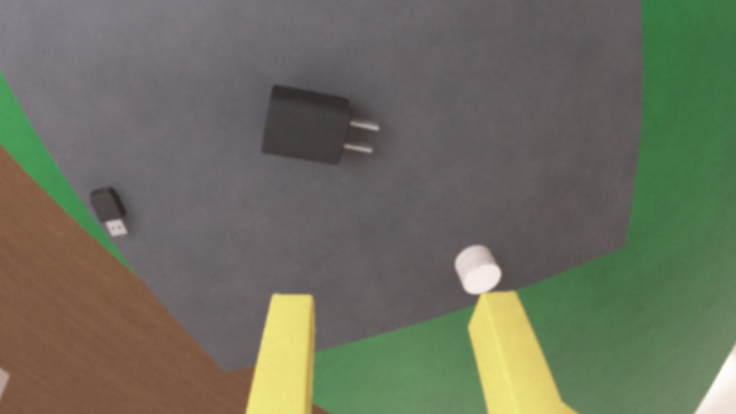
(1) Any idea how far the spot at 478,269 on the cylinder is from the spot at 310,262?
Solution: ~11.2 cm
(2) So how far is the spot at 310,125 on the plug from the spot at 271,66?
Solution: ~3.9 cm
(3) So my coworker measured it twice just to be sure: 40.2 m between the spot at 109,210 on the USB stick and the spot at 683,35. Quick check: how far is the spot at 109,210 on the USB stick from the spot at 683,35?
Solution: Roughly 40.2 cm. The 40.2 m figure must have the wrong number or unit.
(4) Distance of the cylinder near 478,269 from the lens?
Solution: ~25.9 cm
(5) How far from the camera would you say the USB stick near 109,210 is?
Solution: ~20.7 cm
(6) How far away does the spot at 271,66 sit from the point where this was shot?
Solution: ~18.8 cm
